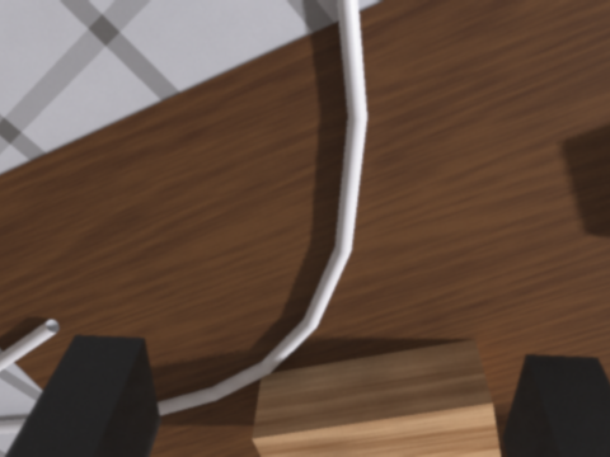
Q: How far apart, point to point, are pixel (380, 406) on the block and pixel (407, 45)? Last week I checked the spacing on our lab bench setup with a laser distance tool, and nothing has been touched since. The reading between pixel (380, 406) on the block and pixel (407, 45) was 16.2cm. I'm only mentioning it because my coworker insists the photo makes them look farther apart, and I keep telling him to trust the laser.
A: The stated value is 16.2cm.
